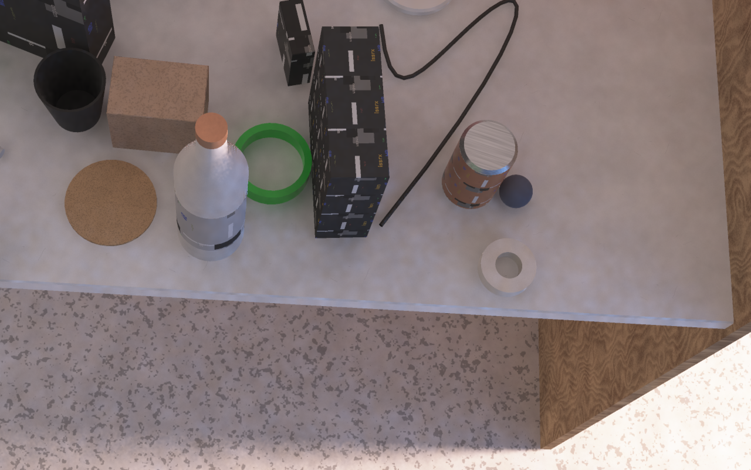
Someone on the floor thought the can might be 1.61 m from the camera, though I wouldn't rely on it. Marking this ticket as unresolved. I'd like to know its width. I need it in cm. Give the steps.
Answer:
Distance: about 139.9 cm
Endpoints: (453, 151), (504, 177)
Apparent span = sqrt((504 - 453)^2 + (177 - 151)^2) = 57 px
Focal length: about 1260 px
Physical span = distance * apparent span / focal length = 139.9 * 57 / 1260 = 6.3 cm
